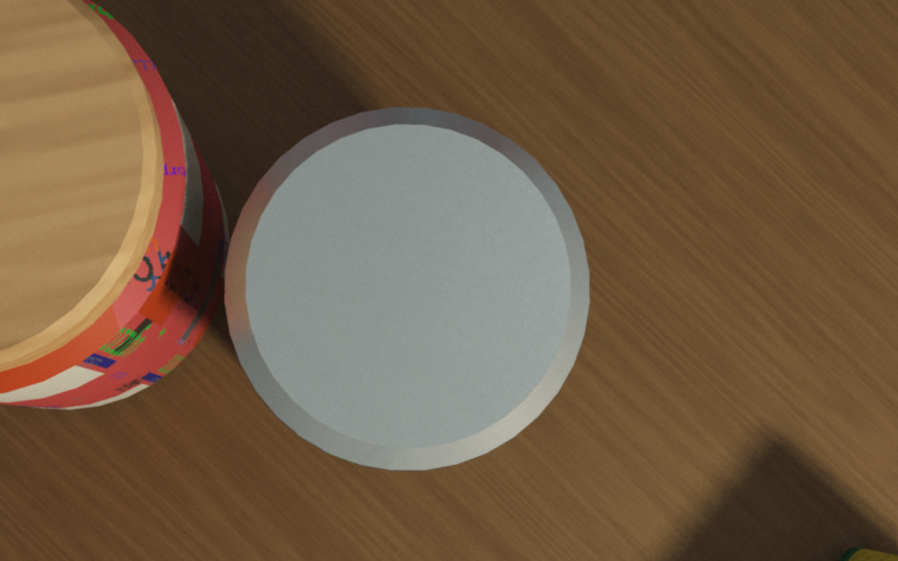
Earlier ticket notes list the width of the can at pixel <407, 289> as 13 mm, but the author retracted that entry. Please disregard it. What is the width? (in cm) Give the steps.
Depth ≈ 27.8 cm
Edges: (224, 288), (588, 288)
Size in pixels = 588 − 224 = 364 px
Focal length ≈ 1550 px
Real size = depth × size in pixels ÷ focal length = 27.8 × 364 ÷ 1550 = 6.5 cm
